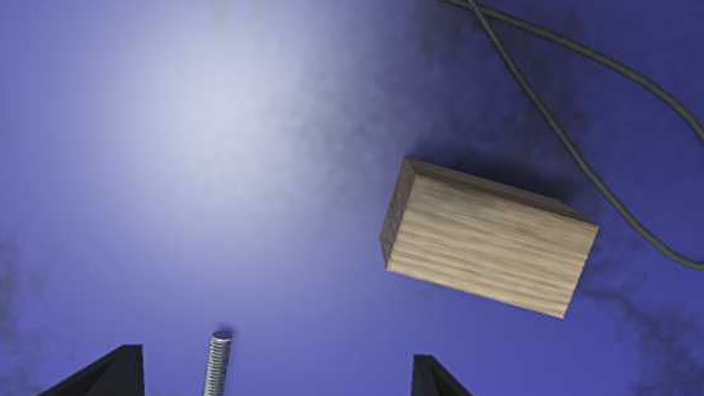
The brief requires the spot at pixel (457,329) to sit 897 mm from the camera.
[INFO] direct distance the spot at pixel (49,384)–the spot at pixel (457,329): 162 mm
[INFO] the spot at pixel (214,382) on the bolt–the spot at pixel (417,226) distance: 103 mm
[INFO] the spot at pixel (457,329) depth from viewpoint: 244 mm
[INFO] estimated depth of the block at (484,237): 197 mm
